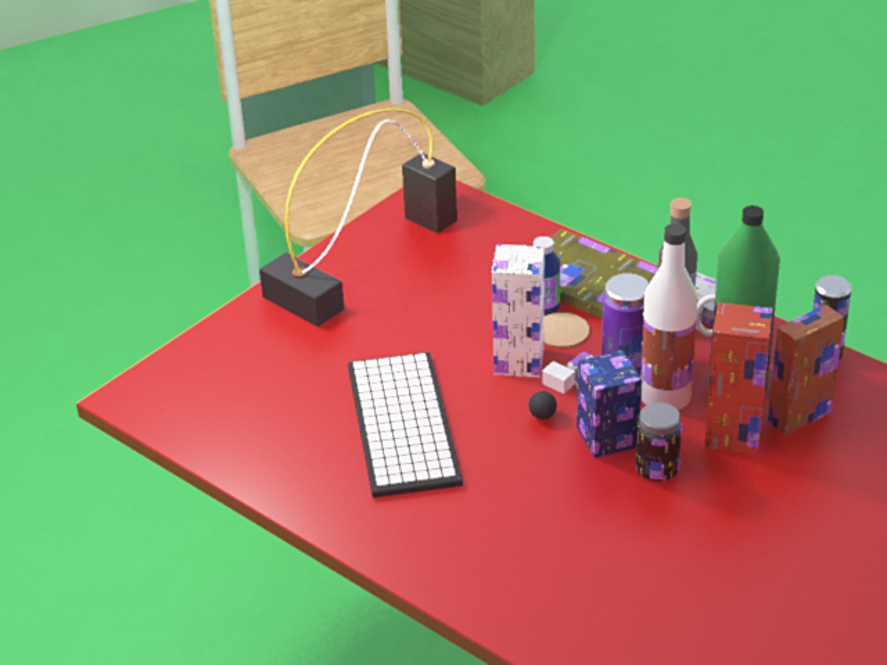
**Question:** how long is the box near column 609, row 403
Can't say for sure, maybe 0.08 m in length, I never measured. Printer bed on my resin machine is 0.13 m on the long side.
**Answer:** 0.15 m.

